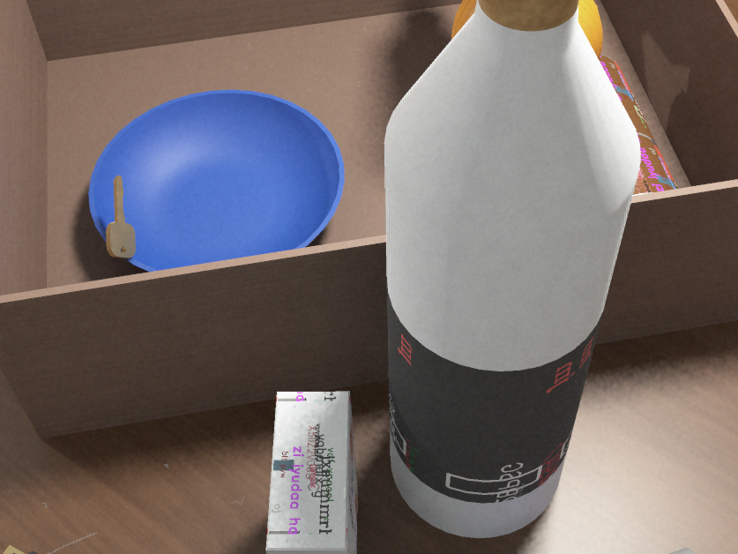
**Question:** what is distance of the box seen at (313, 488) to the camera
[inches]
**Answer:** Roughly 17 inches.

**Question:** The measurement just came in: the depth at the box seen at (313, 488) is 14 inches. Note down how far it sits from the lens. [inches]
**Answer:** From what you told me, 14 inches.

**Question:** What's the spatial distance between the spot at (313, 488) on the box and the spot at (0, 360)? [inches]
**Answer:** It comes to 5 inches.

